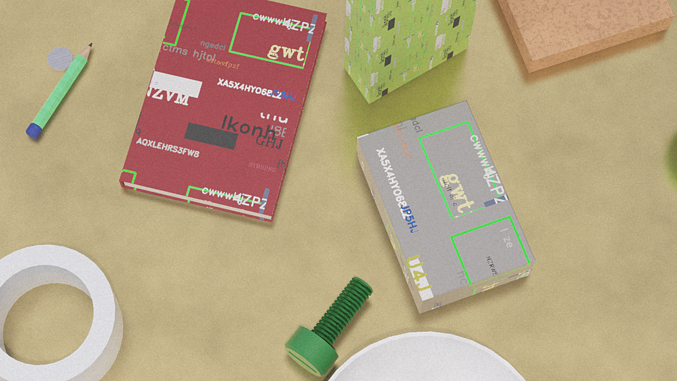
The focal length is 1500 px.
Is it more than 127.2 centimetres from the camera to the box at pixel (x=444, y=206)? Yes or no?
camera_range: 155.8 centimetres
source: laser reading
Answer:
Yes.
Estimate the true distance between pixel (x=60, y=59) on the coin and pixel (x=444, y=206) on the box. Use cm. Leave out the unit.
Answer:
46.1
